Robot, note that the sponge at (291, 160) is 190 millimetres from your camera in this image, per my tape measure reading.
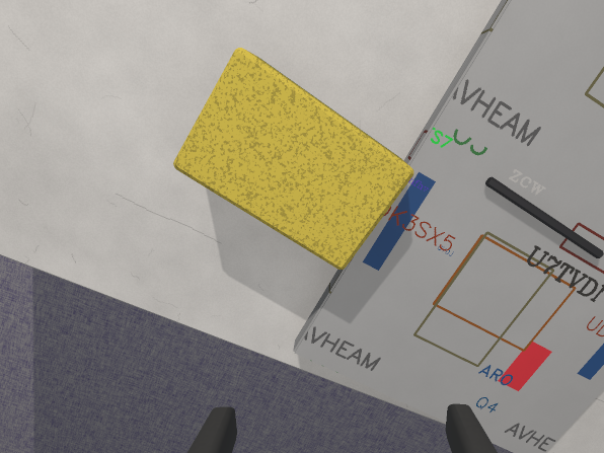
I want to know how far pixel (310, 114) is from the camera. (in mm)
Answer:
183 millimetres.
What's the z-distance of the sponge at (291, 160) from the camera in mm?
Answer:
190 millimetres.
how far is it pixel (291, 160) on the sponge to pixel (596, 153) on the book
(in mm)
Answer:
167 millimetres.
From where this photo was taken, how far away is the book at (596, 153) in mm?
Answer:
200 millimetres.
